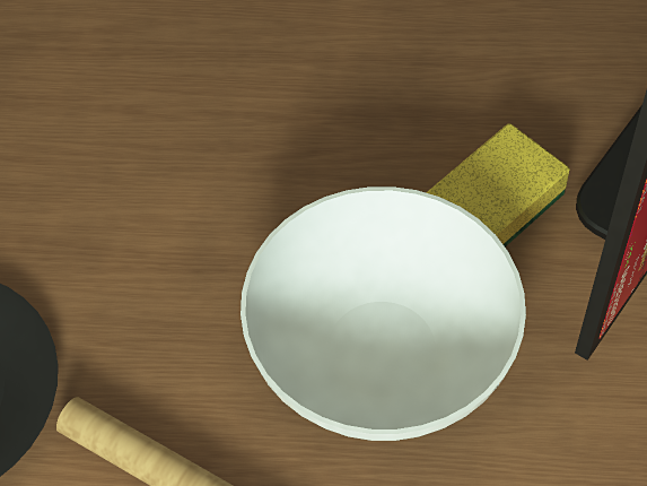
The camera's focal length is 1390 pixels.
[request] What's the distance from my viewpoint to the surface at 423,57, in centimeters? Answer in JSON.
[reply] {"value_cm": 103}
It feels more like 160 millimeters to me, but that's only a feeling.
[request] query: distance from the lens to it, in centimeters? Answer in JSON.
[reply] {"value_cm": 103}
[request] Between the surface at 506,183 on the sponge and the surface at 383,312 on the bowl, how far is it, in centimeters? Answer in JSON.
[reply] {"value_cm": 12.1}
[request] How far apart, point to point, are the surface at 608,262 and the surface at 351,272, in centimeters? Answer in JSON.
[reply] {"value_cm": 27.9}
